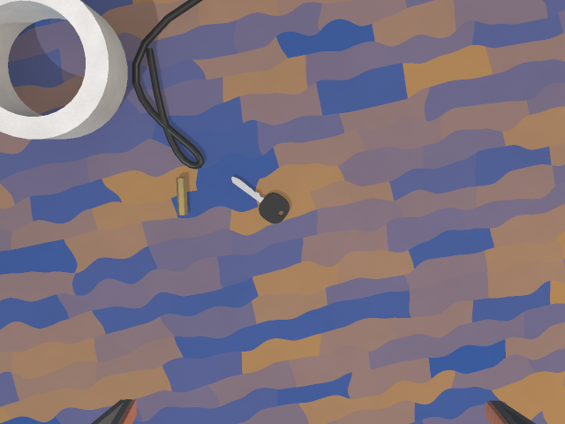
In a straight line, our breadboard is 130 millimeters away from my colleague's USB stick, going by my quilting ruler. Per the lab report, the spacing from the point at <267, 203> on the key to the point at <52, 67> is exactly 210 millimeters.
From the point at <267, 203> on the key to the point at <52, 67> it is 210 millimeters.
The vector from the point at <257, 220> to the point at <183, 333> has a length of 124 millimeters.
